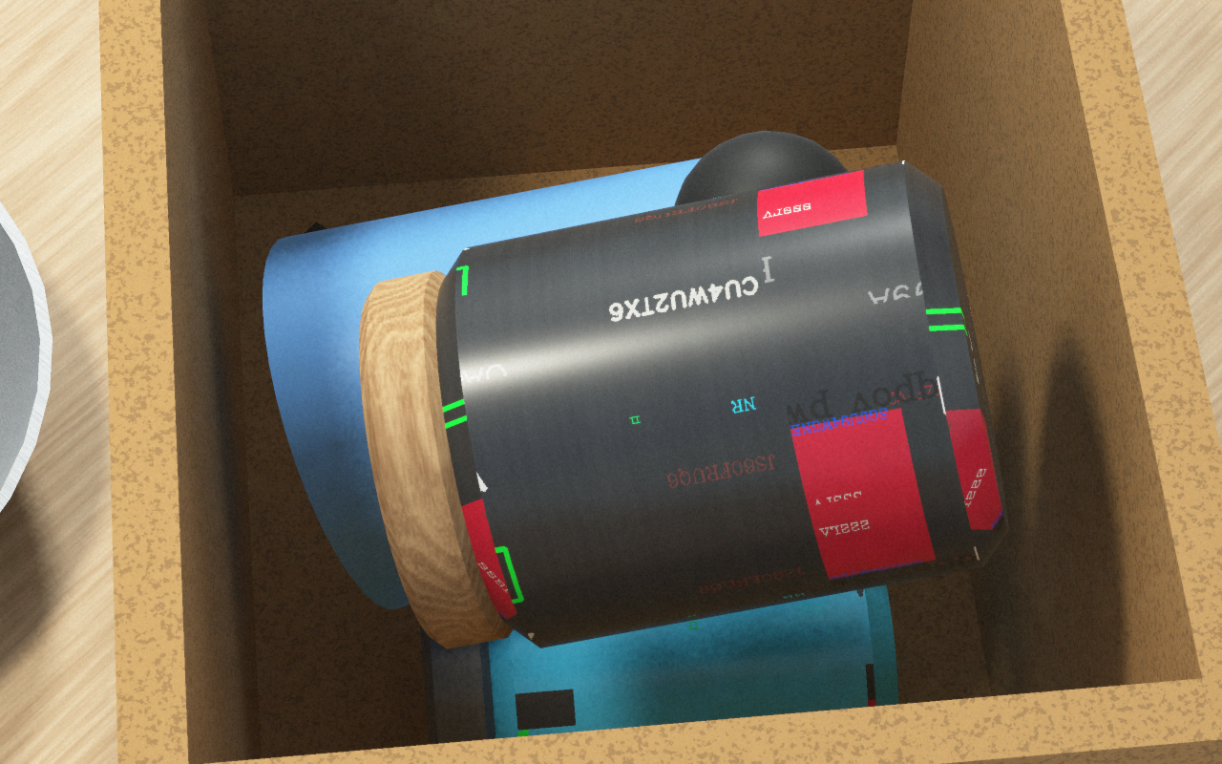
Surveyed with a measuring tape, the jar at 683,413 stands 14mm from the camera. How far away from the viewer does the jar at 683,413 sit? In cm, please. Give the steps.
14mm can't be right, so I'll go by the picture.
Physical size ≈ 7.7 cm
Edge pixels: (637, 213), (714, 615)
Size in the image = √((714 - 637)² + (615 - 213)²) = 409 px
Focal length ≈ 3590 px
Depth = focal length · physical size / size in the image = 3590 · 7.7 / 409 = 67.6 cm
